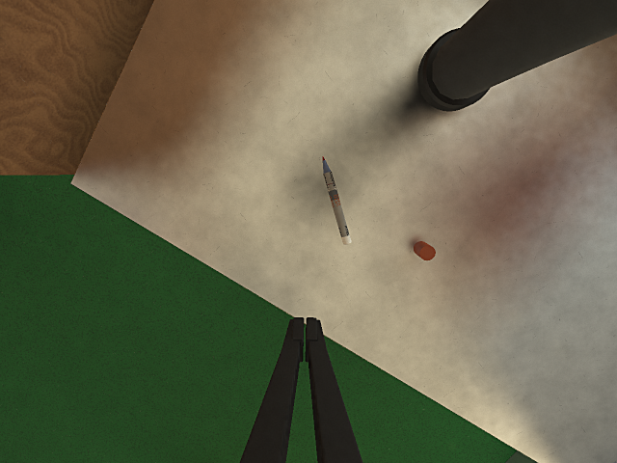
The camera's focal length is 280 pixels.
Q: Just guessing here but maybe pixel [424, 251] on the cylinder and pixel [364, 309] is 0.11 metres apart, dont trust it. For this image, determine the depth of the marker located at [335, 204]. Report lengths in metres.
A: 0.381 metres.
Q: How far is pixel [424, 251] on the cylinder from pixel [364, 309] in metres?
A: 0.125 metres.
